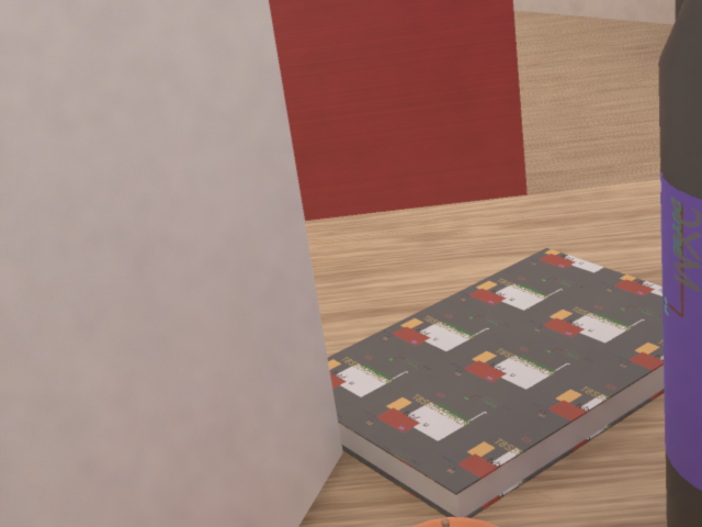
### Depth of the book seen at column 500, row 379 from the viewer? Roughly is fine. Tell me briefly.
Roughly 51 cm.

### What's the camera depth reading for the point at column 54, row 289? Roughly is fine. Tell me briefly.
Roughly 30 cm from the viewpoint.

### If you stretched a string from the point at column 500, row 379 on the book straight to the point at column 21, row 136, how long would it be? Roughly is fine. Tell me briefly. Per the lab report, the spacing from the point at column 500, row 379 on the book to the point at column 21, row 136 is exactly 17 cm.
From what you told me, 17 cm.

